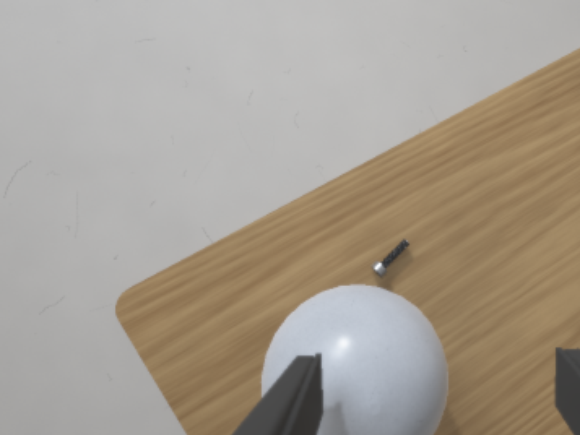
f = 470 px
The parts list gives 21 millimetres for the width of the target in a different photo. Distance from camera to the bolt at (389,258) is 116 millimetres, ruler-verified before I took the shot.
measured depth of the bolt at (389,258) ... 116 millimetres
